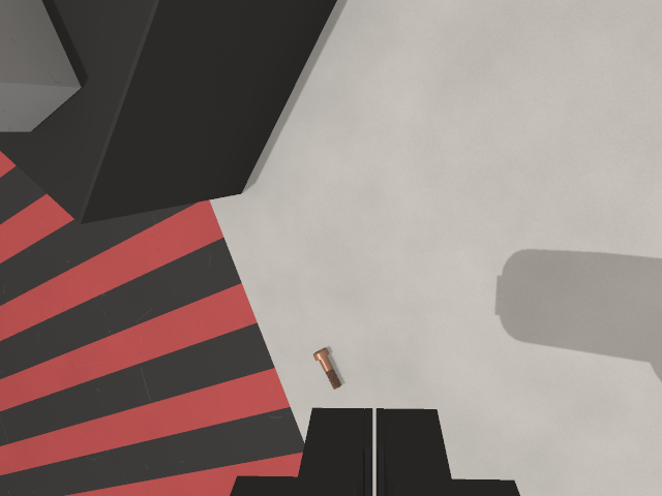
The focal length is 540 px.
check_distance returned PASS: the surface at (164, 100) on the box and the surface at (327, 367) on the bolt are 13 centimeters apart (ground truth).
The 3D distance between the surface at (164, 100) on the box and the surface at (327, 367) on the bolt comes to 13 centimeters.
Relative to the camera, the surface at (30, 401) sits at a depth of 36 centimeters.
